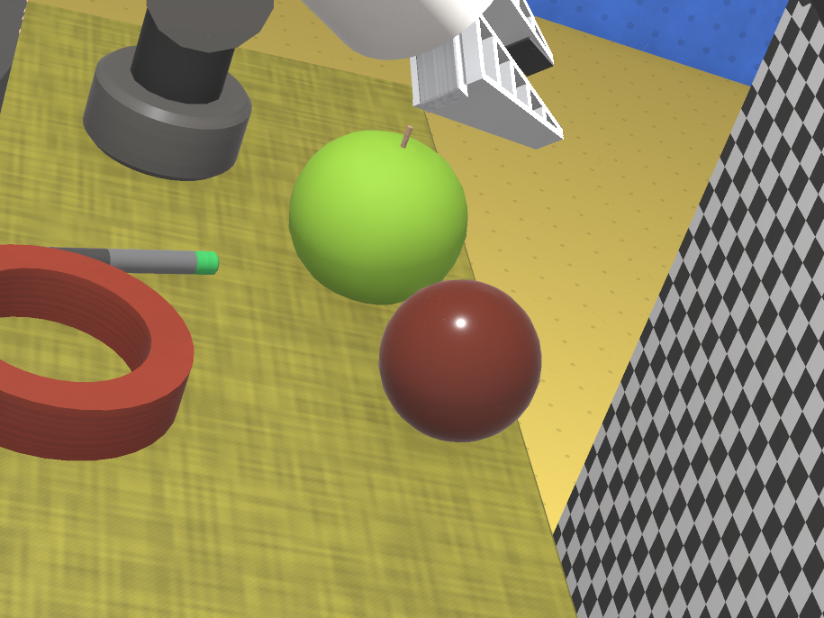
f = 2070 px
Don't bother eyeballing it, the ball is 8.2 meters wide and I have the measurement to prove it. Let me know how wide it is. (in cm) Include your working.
8.2 meters can't be right, so I'll go by the picture.
Distance: about 83.4 cm
Edges: (379, 360), (541, 360)
Apparent size = 541 - 379 = 162 px
True size = distance * apparent size / focal length = 83.4 * 162 / 2070 = 6.5 cm
